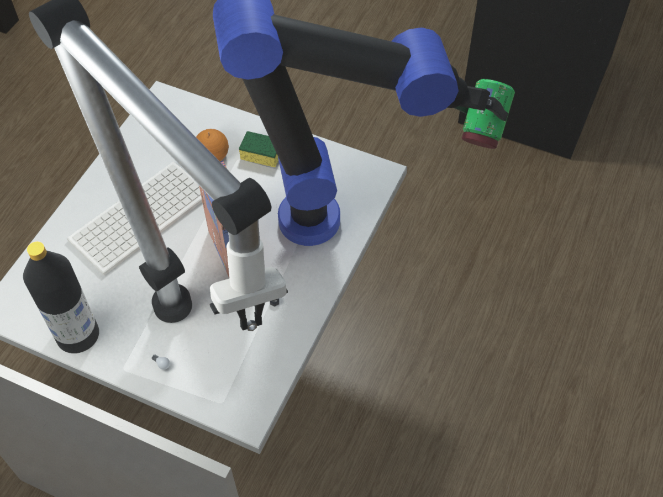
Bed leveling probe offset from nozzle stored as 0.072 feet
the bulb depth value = 5.9 feet
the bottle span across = 0.3 feet
